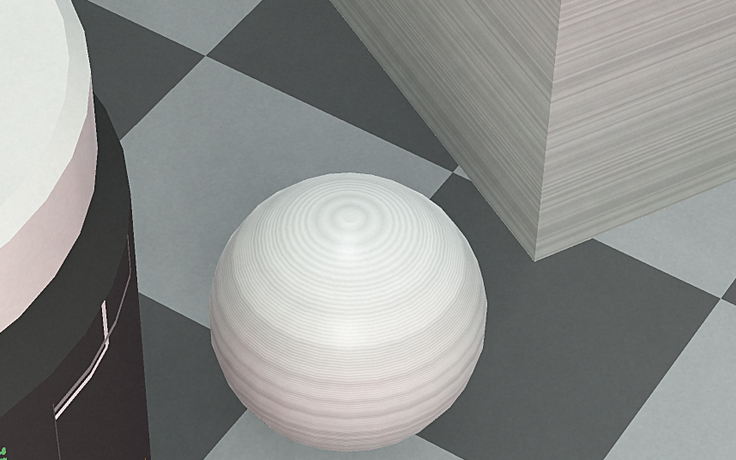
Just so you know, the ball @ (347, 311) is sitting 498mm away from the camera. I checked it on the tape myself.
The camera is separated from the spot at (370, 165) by 599mm.
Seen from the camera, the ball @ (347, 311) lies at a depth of 498mm.
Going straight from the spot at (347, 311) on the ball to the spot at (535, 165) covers 80mm.
